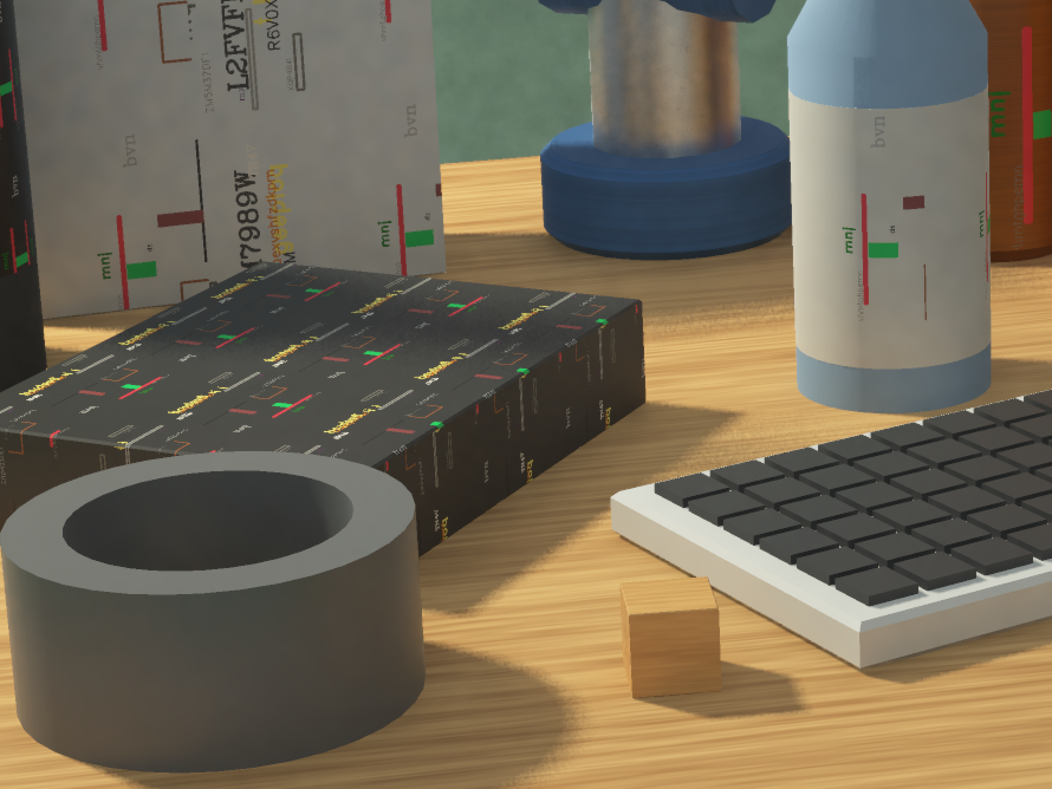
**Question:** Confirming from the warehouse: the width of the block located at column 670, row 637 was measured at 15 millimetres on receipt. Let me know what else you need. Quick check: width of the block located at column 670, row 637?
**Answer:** 15 millimetres

